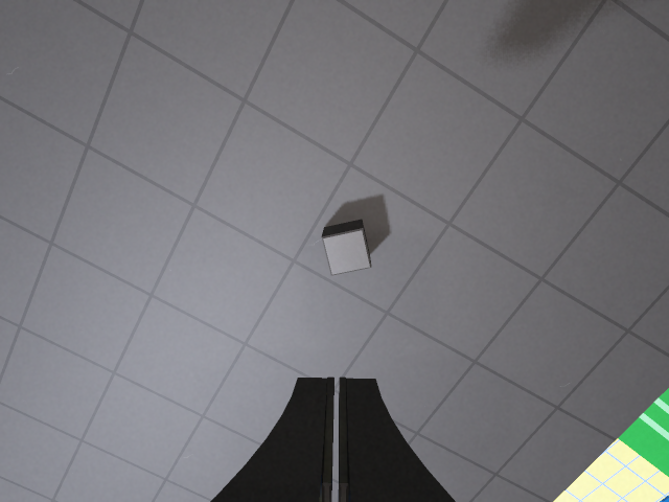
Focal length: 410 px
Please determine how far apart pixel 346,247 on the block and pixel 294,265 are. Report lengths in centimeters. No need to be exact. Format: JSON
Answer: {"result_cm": 4}
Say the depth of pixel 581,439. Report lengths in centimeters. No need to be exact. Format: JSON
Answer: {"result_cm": 24}
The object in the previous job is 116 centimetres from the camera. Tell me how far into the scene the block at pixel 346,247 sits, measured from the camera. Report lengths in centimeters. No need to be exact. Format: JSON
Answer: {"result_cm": 19}
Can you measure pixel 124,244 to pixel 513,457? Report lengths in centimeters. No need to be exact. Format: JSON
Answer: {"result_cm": 25}
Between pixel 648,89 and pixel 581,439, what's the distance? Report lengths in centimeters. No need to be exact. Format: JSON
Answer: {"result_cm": 19}
